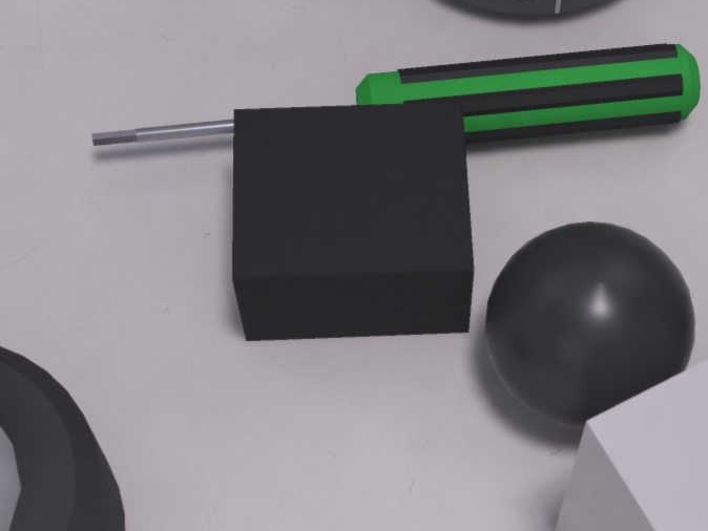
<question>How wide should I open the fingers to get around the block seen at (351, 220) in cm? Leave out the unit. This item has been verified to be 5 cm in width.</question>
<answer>5</answer>
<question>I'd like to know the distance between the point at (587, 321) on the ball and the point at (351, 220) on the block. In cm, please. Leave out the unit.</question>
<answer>6</answer>
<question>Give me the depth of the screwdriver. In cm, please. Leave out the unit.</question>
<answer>34</answer>
